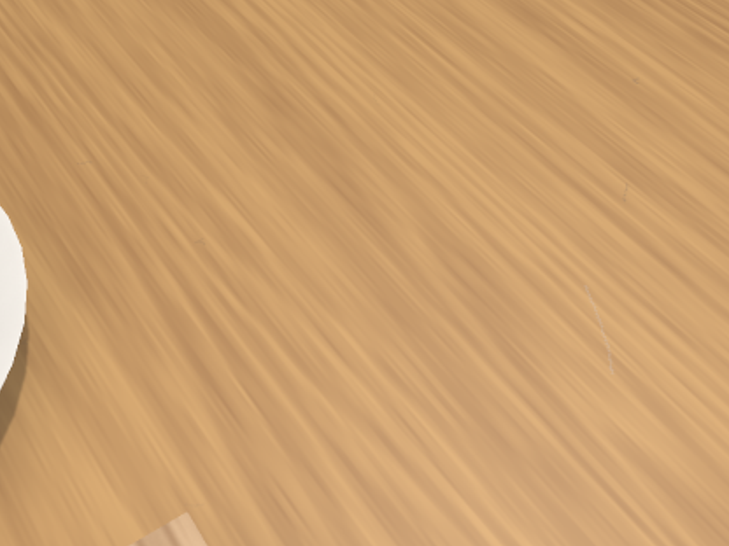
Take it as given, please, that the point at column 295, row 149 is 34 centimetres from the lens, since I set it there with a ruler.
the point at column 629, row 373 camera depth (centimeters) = 27.8
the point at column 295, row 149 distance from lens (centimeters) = 34
